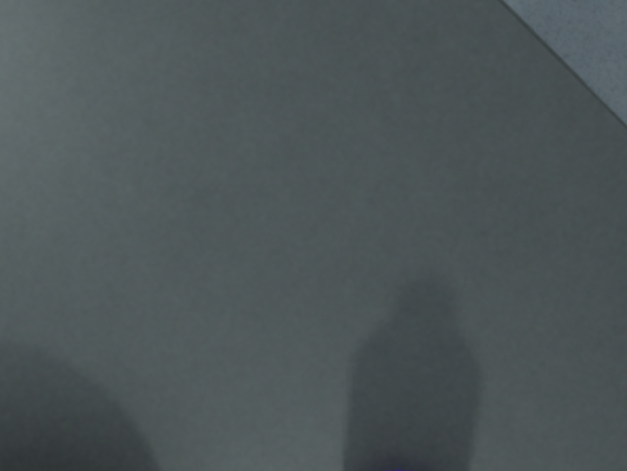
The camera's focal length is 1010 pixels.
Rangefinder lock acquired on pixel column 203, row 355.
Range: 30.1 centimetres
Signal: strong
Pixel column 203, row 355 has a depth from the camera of 30.1 centimetres.
